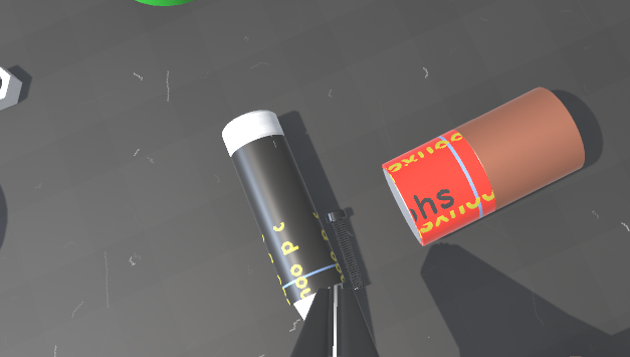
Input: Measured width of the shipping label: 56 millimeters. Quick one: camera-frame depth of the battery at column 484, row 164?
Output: I'd estimate 157 millimeters.
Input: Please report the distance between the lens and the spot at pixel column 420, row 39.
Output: Depth: 193 millimeters.
